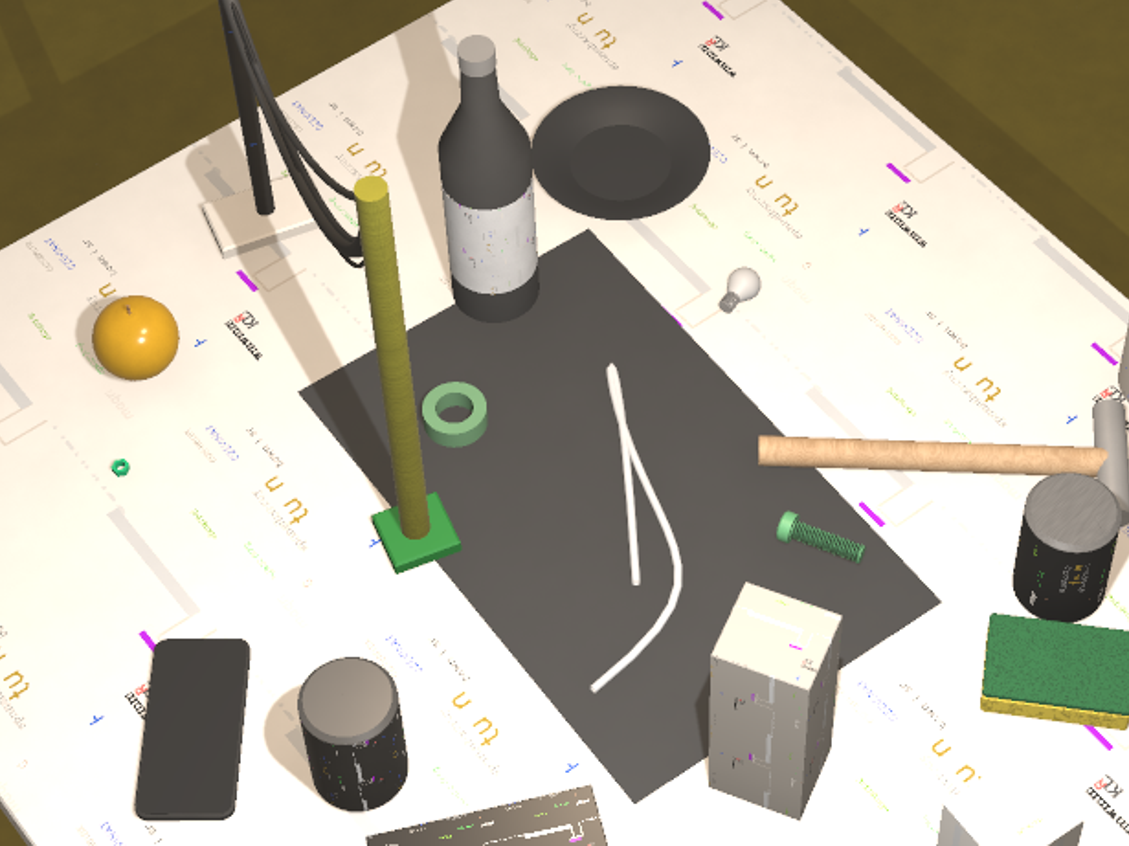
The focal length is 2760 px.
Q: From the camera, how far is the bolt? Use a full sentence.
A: The distance from the camera to the bolt is 7 feet.
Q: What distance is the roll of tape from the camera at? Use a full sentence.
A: The roll of tape sits 7 feet from the camera.
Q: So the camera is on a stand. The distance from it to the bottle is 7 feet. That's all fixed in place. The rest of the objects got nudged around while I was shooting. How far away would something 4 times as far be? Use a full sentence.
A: It works out to 28 feet.
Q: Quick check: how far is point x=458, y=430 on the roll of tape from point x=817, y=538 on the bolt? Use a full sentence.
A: Taking depth into account, point x=458, y=430 on the roll of tape and point x=817, y=538 on the bolt are 1 foot apart.
